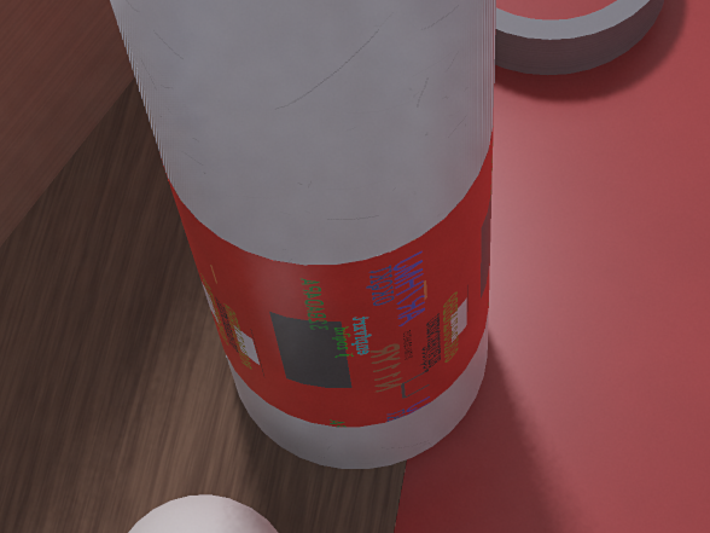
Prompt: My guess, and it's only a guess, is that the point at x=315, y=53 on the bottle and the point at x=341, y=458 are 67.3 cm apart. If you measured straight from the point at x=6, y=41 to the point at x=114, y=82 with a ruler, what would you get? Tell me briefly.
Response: Around 8.2 cm, point to point.

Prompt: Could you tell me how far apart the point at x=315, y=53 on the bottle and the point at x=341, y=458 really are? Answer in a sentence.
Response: It's about 23.3 cm.

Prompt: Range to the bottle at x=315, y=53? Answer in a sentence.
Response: I'd say 34.2 cm.

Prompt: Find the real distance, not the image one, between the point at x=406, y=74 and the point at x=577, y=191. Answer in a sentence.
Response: It comes to 25.9 cm.

